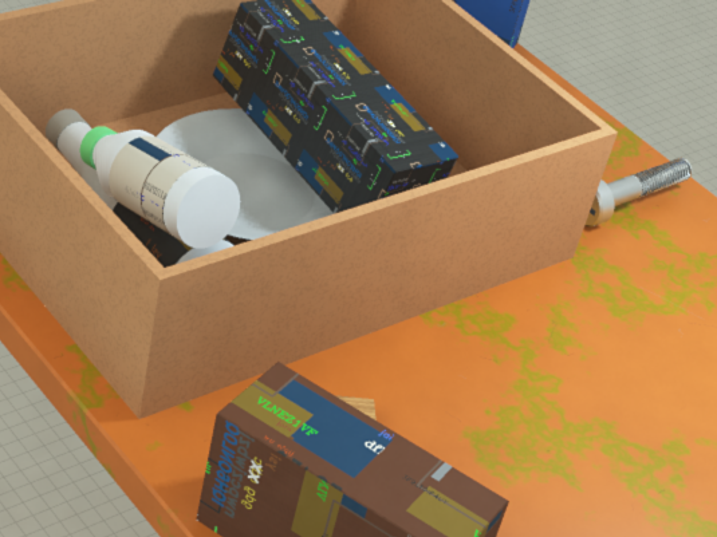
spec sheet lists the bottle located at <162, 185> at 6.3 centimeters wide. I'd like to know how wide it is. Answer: From what you told me, 6.3 centimeters.
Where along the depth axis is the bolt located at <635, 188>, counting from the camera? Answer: 170.8 centimeters.
